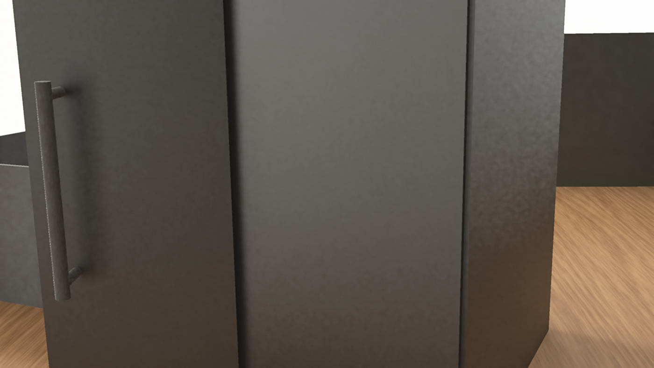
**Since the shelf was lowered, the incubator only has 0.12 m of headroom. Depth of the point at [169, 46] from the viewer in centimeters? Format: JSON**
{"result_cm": 54.2}

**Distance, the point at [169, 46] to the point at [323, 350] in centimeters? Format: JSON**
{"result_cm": 25.2}

